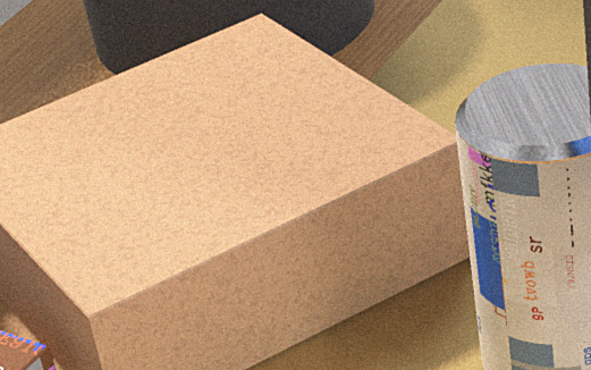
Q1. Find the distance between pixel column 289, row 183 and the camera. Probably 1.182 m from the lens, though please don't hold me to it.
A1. ~0.729 m

